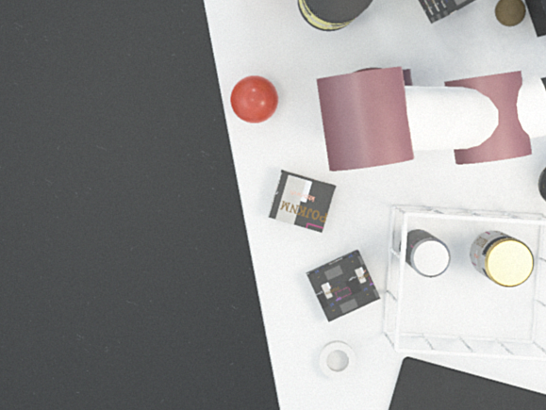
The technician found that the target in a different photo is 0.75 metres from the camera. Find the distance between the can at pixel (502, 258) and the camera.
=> 1.7 metres
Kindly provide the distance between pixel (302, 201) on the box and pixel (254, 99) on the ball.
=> 0.16 metres
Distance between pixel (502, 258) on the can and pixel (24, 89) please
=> 1.28 metres
